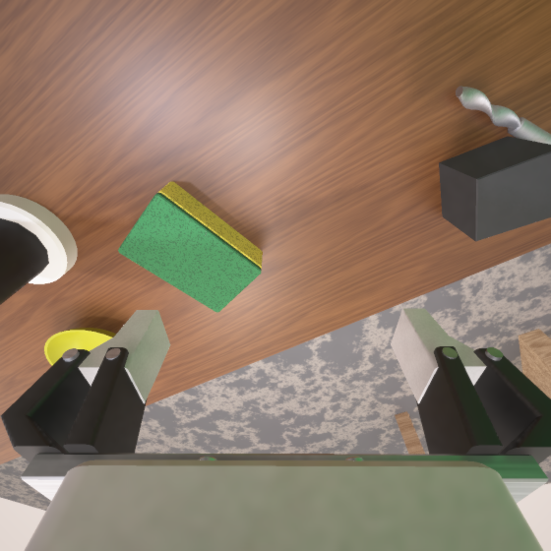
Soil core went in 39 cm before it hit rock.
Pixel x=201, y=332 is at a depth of 35 cm.
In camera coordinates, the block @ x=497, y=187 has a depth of 19 cm.
